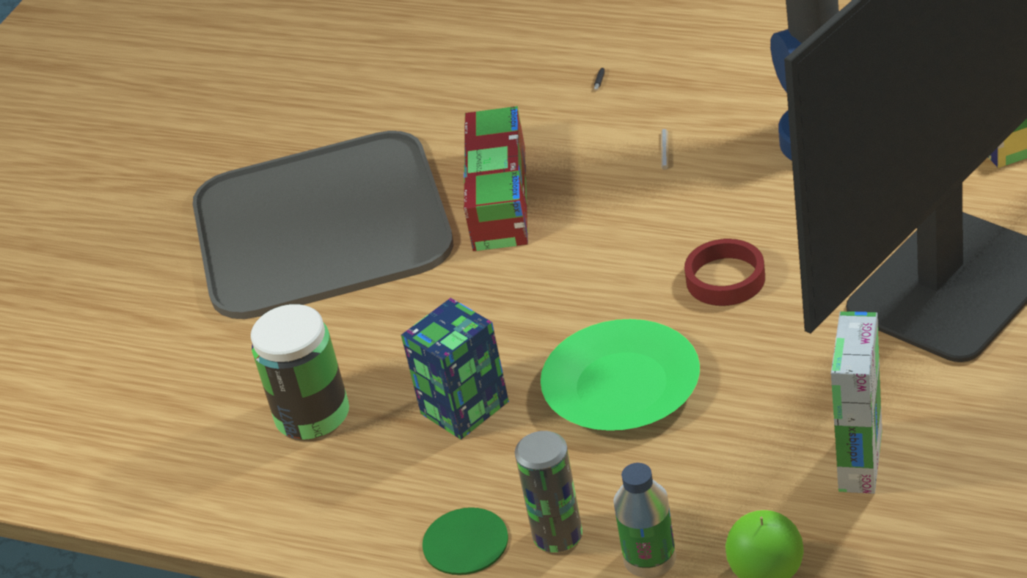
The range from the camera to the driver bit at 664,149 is 2.57 meters.
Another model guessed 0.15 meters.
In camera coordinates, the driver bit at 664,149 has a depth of 2.57 meters.
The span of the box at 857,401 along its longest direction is 0.19 meters.
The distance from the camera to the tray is 2.56 meters.
